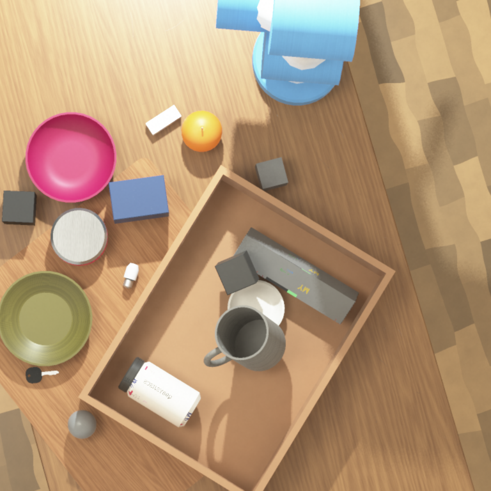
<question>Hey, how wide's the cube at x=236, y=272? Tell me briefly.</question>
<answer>Just about 5 cm.</answer>
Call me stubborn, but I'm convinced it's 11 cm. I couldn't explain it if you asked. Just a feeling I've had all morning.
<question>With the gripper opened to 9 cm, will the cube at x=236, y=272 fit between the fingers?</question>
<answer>Yes</answer>
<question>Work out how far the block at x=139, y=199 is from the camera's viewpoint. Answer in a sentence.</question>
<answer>Its depth is about 272 cm.</answer>
